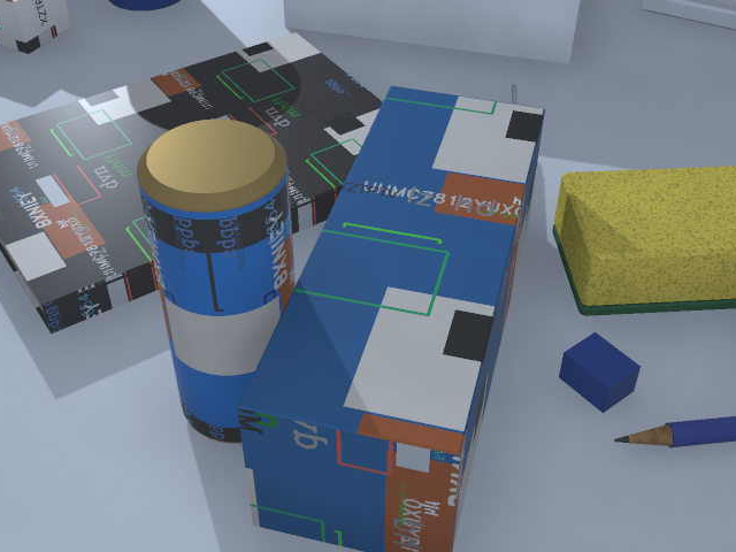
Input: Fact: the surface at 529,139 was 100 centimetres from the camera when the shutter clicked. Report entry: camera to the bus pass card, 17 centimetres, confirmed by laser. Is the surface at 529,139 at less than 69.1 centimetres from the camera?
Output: no
